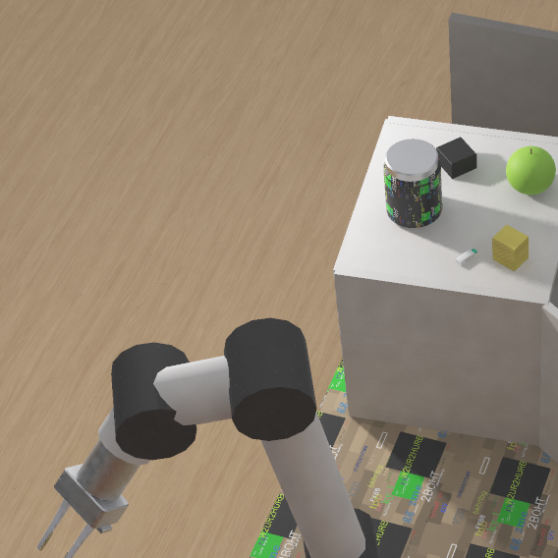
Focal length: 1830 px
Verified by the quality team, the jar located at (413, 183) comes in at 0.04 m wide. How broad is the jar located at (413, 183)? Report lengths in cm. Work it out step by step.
Real size ≈ 4.0 cm (your figure)
So the width is 4.0 cm.
